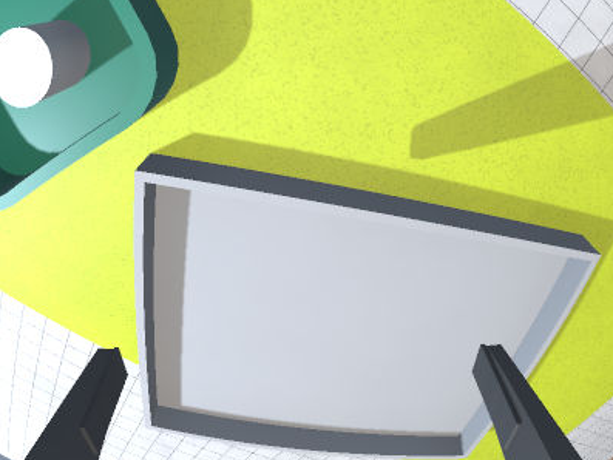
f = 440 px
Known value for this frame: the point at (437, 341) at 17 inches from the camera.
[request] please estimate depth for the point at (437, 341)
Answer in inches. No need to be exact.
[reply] 17 inches
